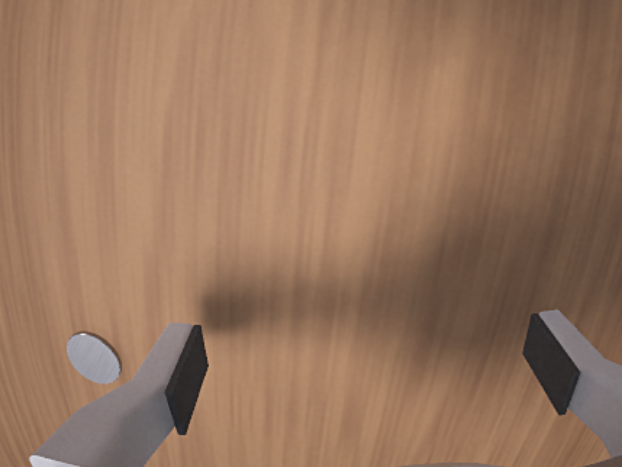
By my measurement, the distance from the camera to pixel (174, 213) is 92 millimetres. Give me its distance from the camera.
92 millimetres.
